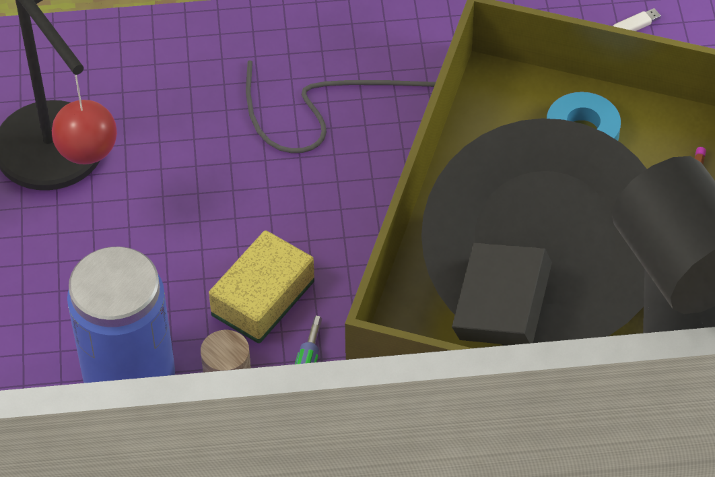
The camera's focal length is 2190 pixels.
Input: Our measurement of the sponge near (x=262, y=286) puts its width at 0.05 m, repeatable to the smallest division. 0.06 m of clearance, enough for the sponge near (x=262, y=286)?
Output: yep
